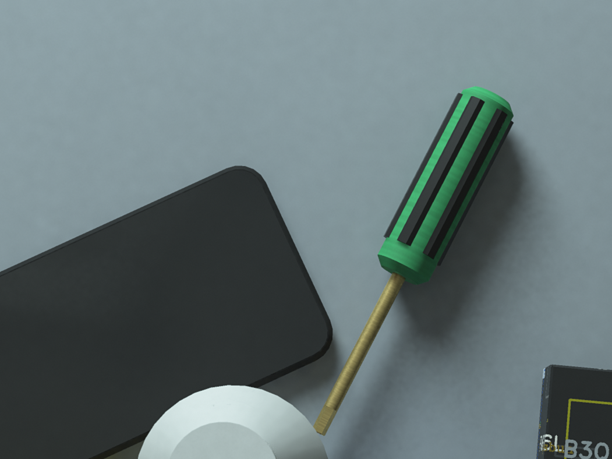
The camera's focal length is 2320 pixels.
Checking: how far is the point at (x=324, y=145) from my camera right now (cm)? About 85.8 cm
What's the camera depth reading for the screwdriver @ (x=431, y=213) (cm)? About 83.3 cm
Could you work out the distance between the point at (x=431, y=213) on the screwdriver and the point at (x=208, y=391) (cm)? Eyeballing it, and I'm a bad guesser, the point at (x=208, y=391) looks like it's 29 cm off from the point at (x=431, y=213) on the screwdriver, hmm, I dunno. About 15.7 cm
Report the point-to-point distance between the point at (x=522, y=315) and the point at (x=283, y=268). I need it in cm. About 8.9 cm
